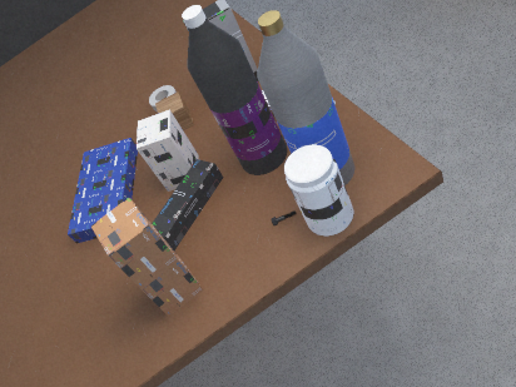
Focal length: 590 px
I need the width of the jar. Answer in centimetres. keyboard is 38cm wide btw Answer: 7.2cm
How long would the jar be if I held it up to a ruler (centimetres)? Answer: 14.2cm
